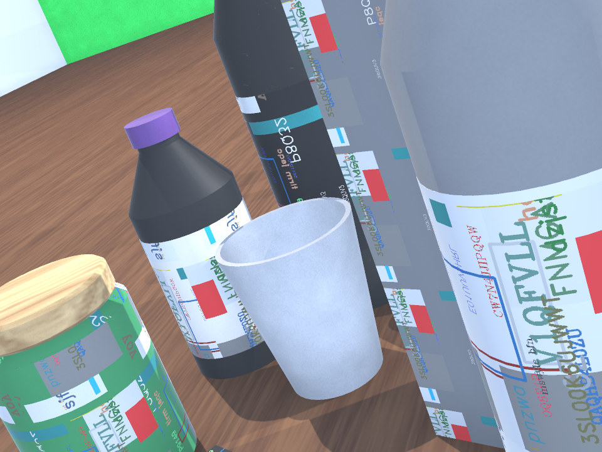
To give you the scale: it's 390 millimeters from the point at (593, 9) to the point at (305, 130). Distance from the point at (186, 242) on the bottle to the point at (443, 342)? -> 242 millimeters
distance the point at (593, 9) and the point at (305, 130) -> 390 millimeters
